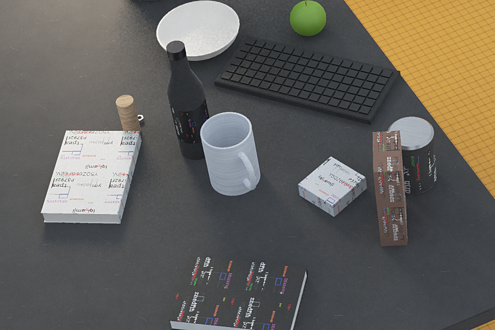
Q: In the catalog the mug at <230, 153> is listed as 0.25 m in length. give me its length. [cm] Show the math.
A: Actual span ≈ 25.0 cm, as given
There's nothing to calculate: the length is 25.0 cm.
